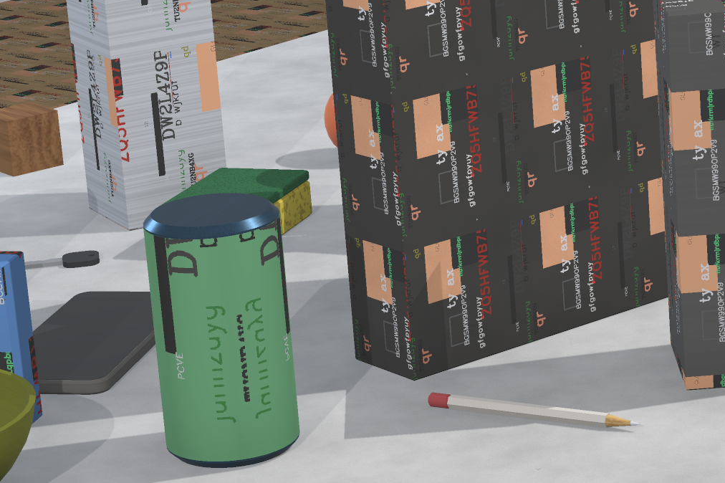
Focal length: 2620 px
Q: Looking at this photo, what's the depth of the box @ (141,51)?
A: 1.67 m
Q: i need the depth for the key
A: 1.62 m
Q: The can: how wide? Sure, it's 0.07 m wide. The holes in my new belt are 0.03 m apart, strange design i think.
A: 0.07 m
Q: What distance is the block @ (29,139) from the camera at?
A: 1.98 m
